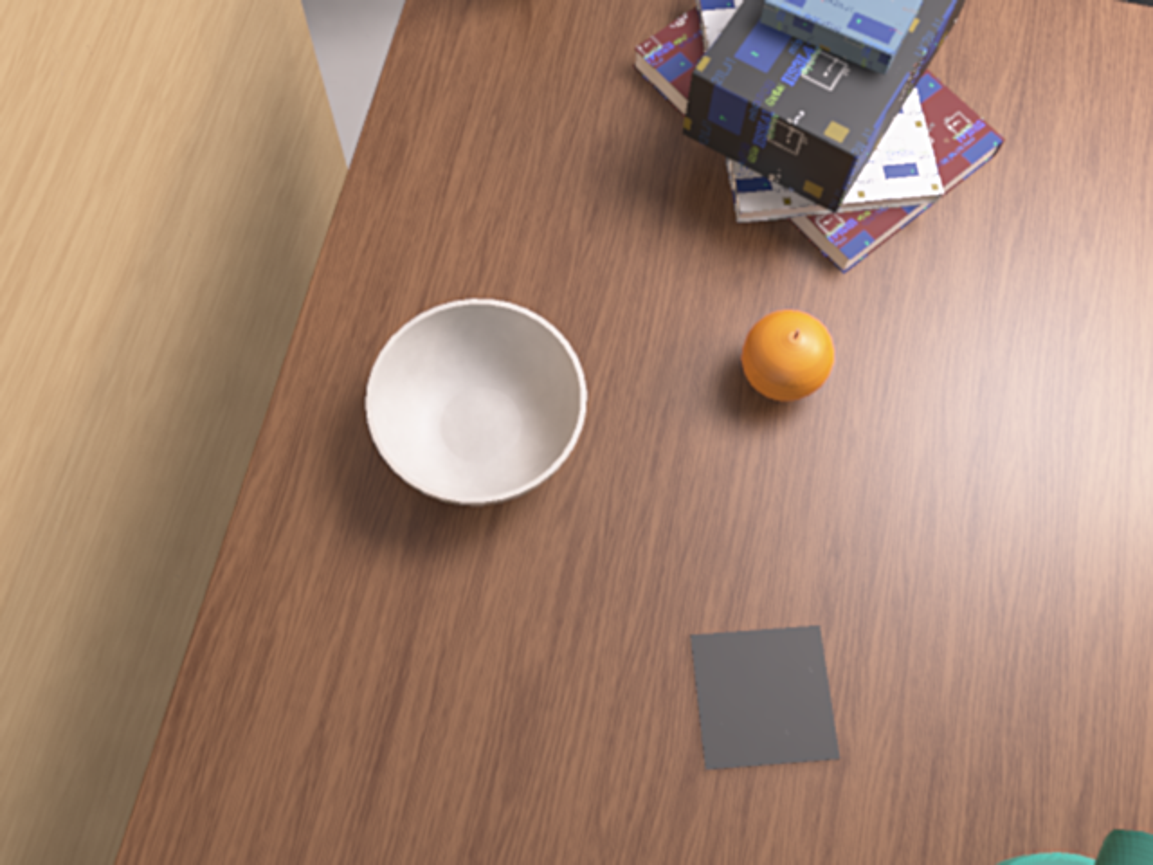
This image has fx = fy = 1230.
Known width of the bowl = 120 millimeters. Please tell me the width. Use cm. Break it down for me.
Real size = 12.0 cm (from the question)
So the width is 12.0 cm.
